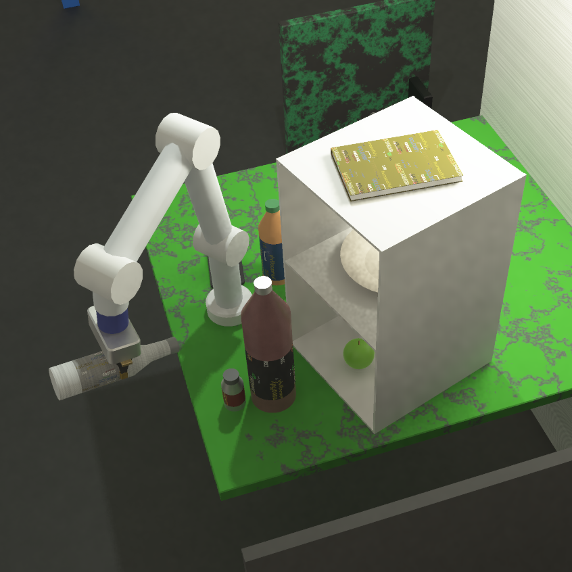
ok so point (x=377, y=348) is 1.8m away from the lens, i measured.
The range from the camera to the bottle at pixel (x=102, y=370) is 1.91m.
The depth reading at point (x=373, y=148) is 1.79m.
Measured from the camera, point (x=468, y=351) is 2.04m away.
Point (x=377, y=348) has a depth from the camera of 1.8m.
